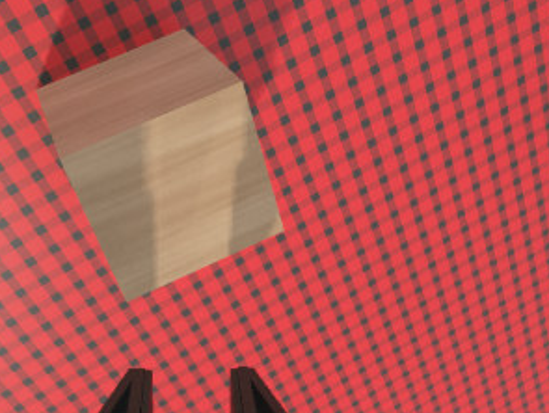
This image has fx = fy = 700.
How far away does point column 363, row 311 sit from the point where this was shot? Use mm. around 293 mm
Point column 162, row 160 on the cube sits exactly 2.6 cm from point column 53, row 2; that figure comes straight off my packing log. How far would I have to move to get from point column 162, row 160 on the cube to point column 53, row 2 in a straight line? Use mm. 26 mm
